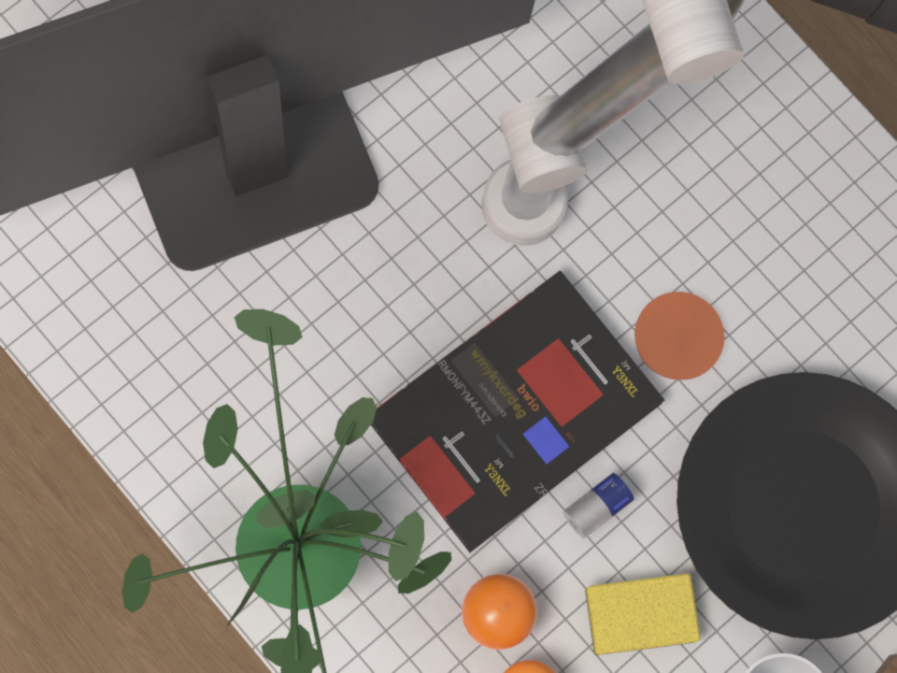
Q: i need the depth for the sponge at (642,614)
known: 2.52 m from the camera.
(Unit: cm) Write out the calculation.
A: Depth ≈ 252.0 cm, as given
No estimate is needed, so the answer is 252.0 cm.
